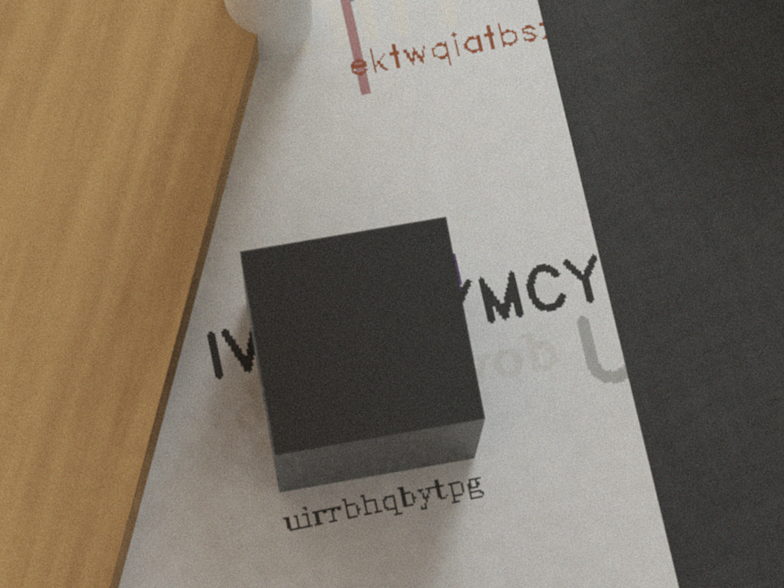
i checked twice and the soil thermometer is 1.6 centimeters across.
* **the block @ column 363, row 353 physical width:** 3.7 centimeters
